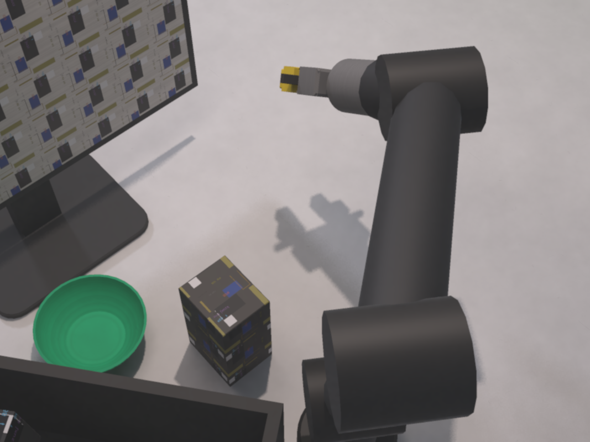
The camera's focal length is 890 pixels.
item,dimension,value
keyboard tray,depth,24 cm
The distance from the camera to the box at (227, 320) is 94 cm.
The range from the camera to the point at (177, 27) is 107 cm.
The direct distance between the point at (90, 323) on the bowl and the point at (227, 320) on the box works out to 22 cm.
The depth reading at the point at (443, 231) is 68 cm.
